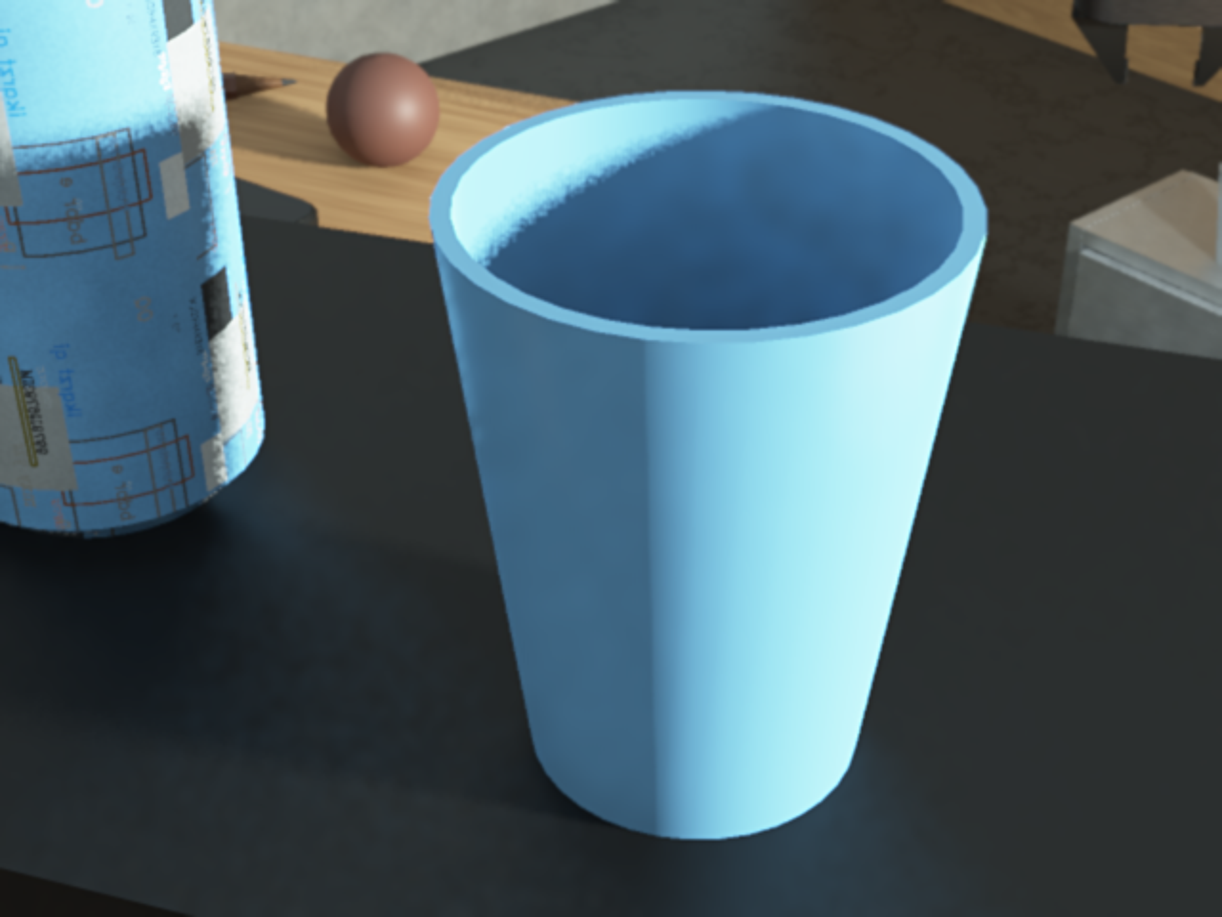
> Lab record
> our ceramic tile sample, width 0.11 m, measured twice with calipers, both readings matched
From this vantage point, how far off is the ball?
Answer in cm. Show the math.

True size ≈ 3.8 cm
Opposite edges: (327, 109), (438, 109)
Size in the image = 438 − 327 = 111 px
Focal length ≈ 1930 px
Depth = focal length × true size / size in the image = 1930 × 3.8 / 111 = 66.1 cm
